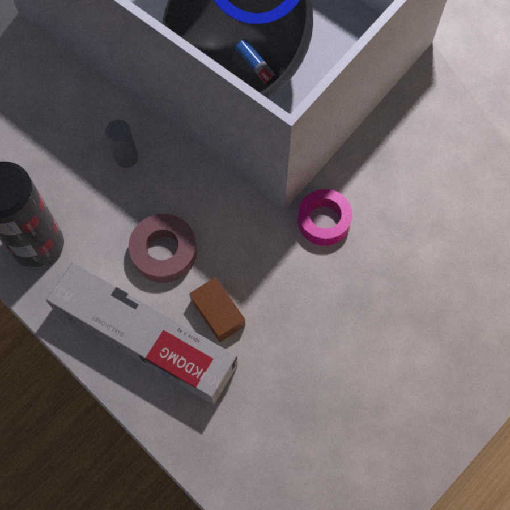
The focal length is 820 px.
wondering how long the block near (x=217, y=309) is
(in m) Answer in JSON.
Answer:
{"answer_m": 0.054}
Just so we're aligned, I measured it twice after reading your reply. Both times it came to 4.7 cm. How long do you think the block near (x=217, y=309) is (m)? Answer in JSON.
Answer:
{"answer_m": 0.047}
